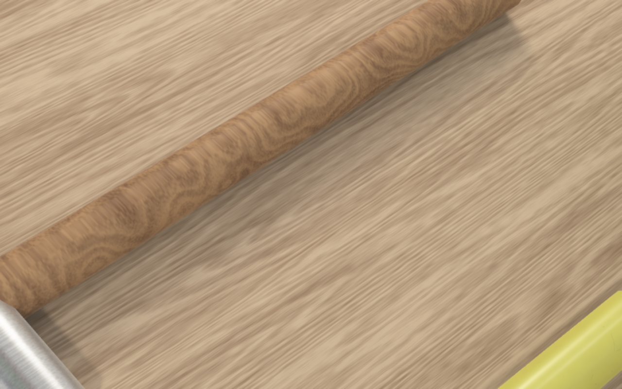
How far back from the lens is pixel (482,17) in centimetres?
around 56.4 centimeters
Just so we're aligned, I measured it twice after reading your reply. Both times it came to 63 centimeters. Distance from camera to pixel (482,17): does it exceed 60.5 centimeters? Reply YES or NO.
YES
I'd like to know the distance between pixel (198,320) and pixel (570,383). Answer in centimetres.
around 16.2 centimeters
